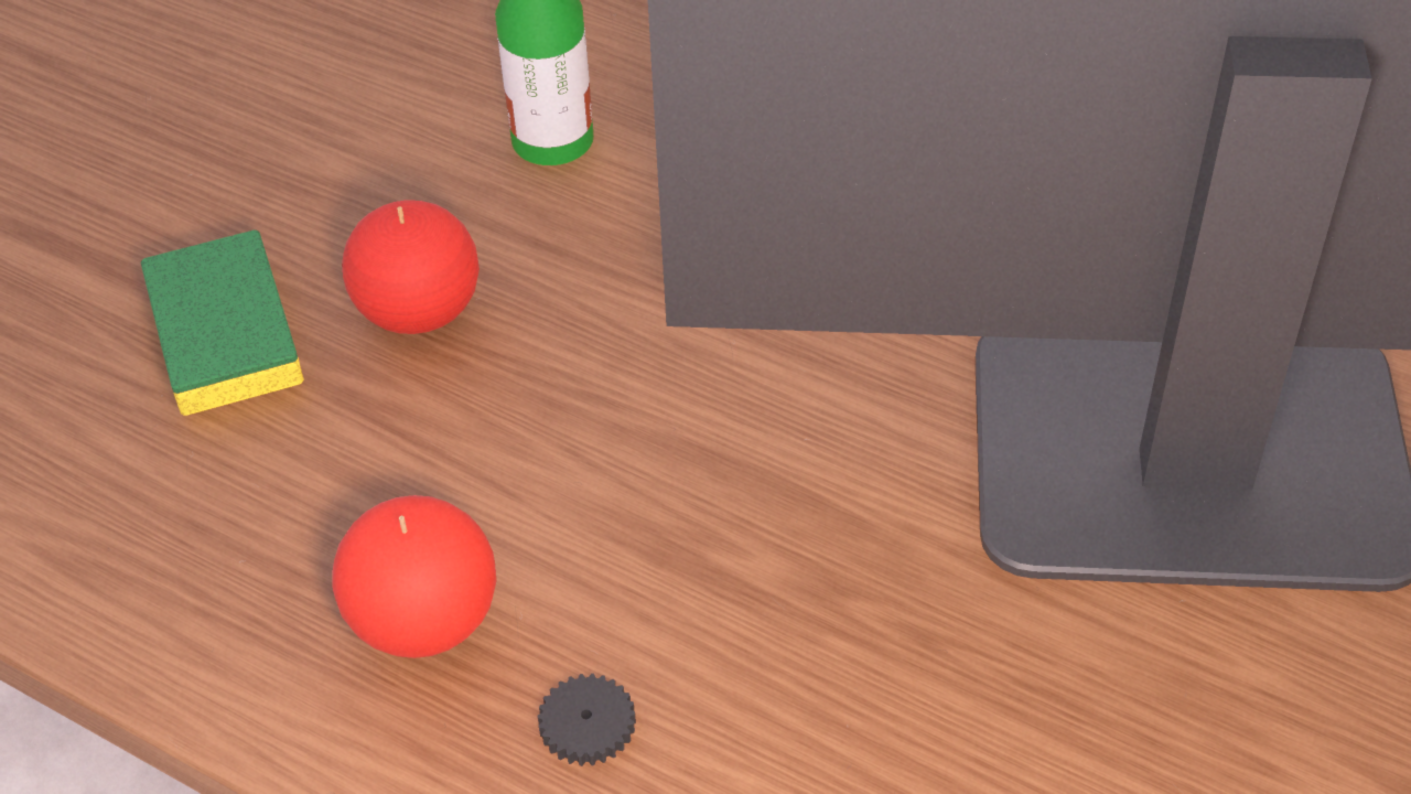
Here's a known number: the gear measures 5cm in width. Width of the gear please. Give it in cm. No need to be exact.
5
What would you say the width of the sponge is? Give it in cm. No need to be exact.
7
